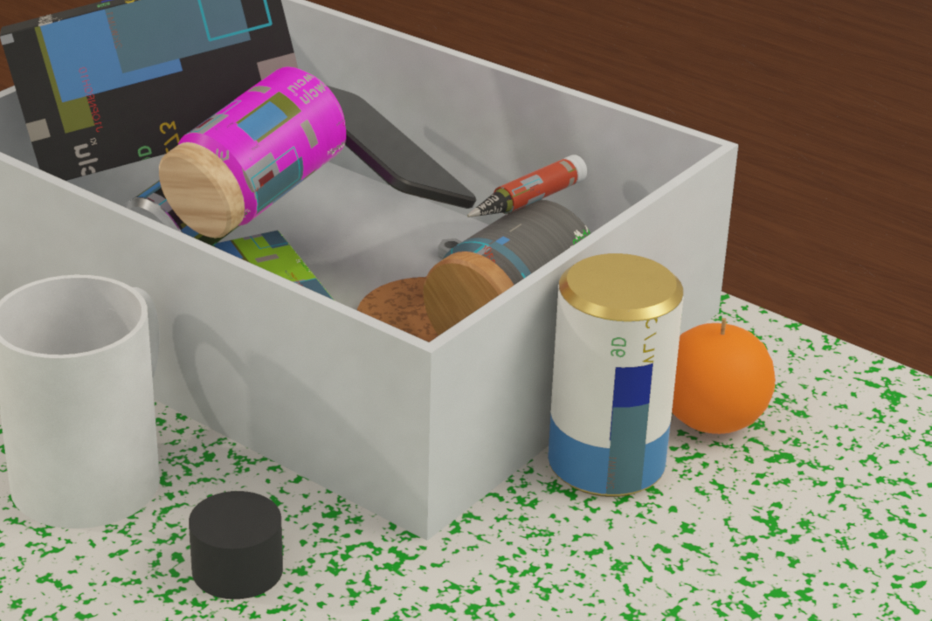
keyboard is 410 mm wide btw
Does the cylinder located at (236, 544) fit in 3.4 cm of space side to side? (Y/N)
N
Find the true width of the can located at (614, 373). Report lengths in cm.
6.4 cm
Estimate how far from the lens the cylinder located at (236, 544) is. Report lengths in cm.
94.2 cm
